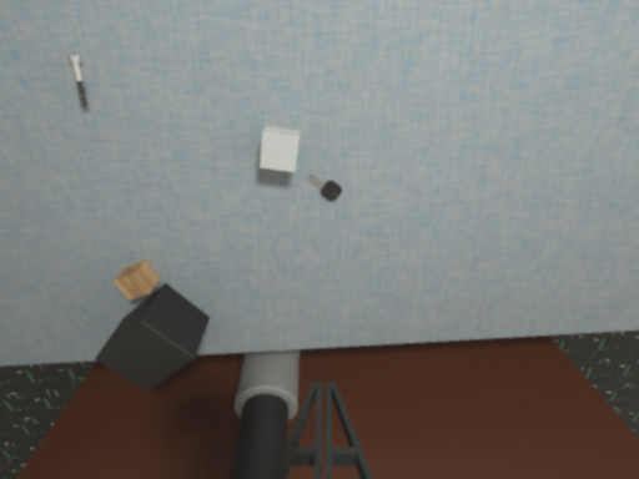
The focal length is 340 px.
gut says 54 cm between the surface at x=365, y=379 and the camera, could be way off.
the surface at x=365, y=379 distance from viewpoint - 62.3 cm.
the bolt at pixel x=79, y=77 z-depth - 29.8 cm.
